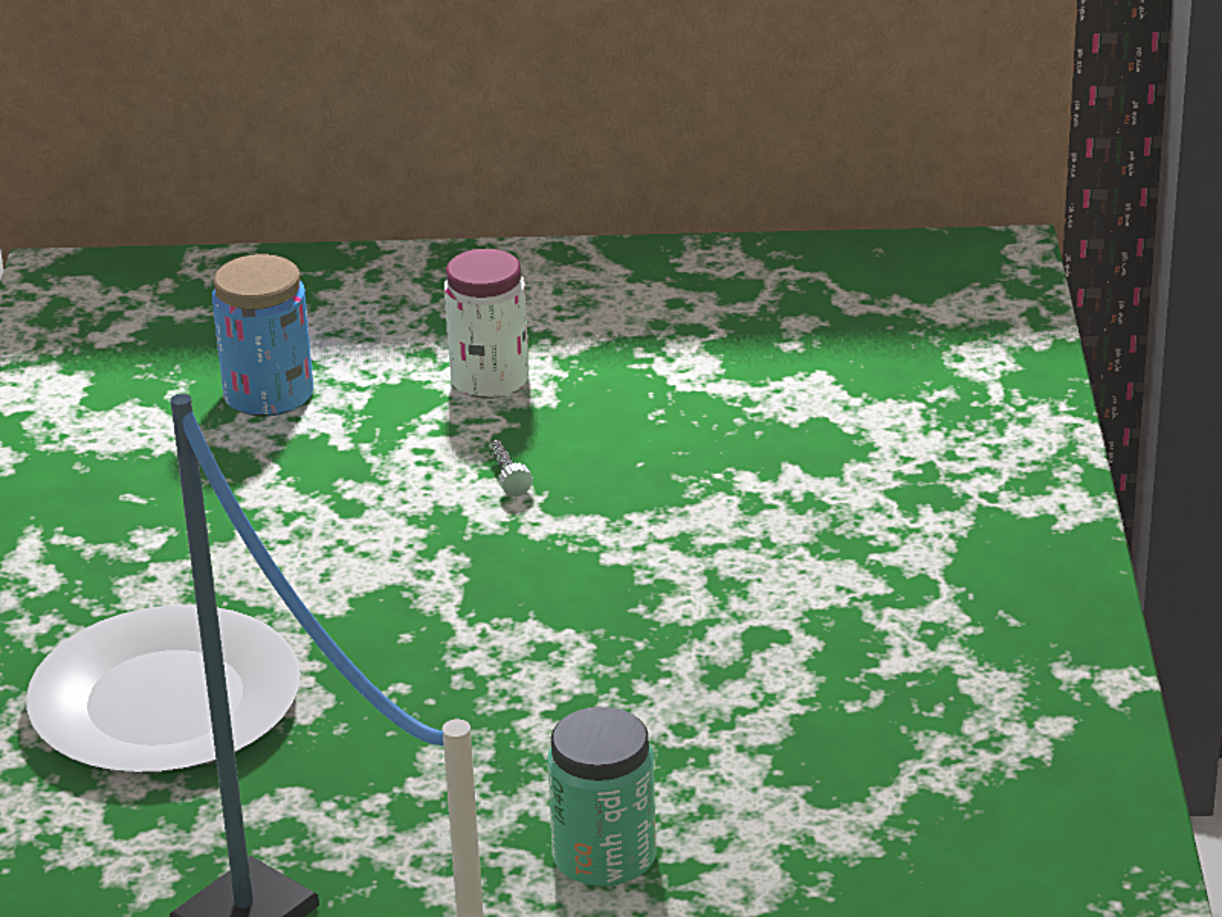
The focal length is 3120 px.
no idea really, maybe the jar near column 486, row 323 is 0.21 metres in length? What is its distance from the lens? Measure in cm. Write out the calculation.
True span ≈ 13.7 cm
Endpoints: (482, 249), (490, 397)
Span in the image = √((490 - 482)² + (397 - 249)²) = 148 px
Distance = focal length · true span / span in the image = 3120 · 13.7 / 148 = 288.8 cm
